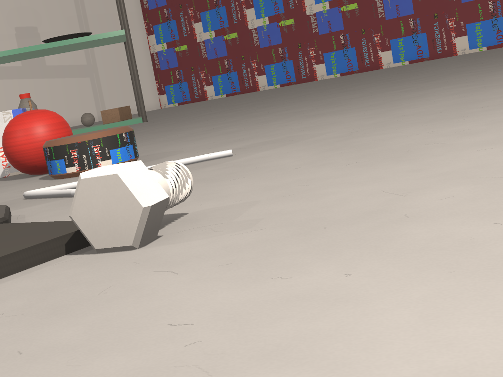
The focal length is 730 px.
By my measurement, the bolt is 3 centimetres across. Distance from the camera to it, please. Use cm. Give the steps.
True size ≈ 3.0 cm (from the question)
Edges: (127, 162), (136, 249)
Apparent size = √((136 − 127)² + (249 − 162)²) = 87 px
Depth = focal length × true size / apparent size = 730 × 3.0 / 87 = 25.2 cm
